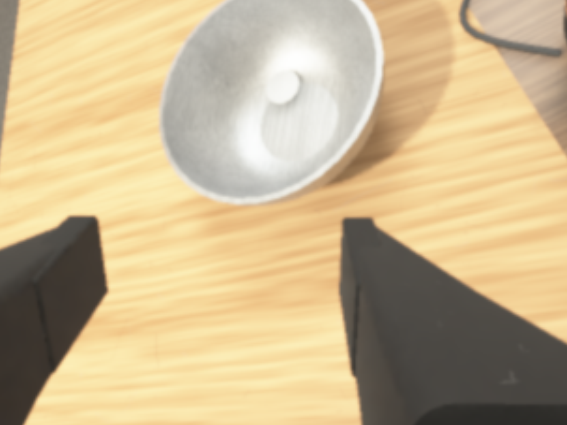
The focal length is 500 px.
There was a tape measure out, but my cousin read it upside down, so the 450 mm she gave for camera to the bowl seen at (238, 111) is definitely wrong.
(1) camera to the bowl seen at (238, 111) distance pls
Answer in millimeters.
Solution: 335 mm
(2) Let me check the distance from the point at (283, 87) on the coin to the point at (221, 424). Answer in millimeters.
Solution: 210 mm
